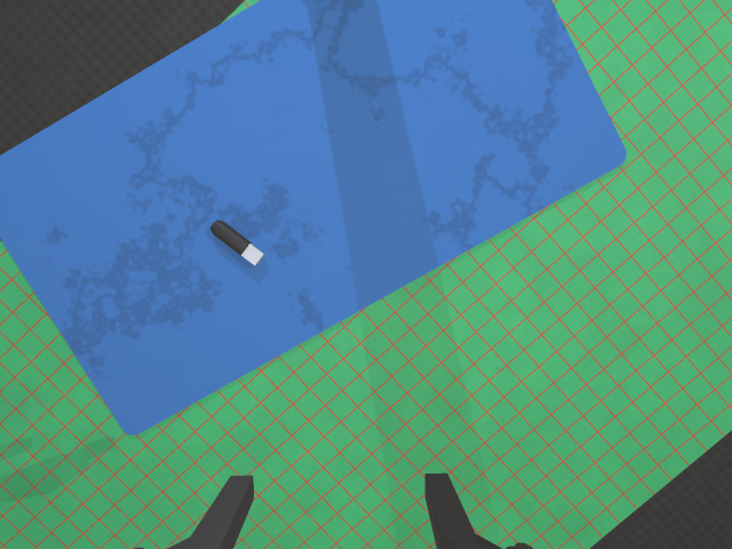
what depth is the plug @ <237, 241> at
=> Approx. 421 millimetres
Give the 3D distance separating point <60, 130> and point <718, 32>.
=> Approx. 645 millimetres
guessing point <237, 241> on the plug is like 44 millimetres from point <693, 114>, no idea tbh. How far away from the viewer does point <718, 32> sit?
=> Approx. 422 millimetres
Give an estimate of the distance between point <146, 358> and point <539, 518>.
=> Approx. 445 millimetres
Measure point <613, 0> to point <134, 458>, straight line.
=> Approx. 663 millimetres
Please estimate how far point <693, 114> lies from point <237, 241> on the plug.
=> Approx. 463 millimetres
